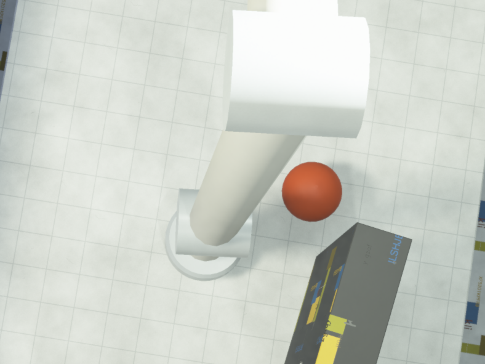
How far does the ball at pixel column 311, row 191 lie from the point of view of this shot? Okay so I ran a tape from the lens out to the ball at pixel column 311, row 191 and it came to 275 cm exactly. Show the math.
Depth = 275.0 cm (as stated)
So the depth is 275.0 cm.
